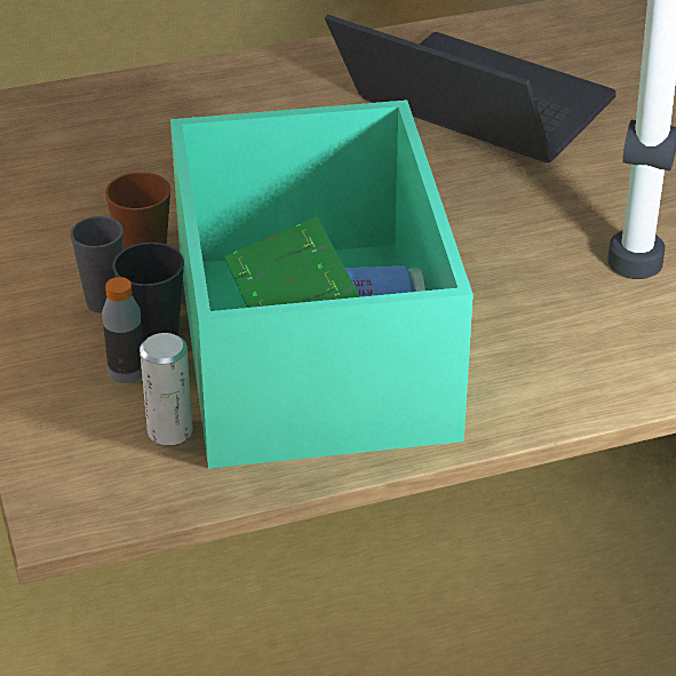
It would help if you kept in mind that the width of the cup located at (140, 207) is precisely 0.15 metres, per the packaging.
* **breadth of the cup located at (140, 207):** 0.15 metres.
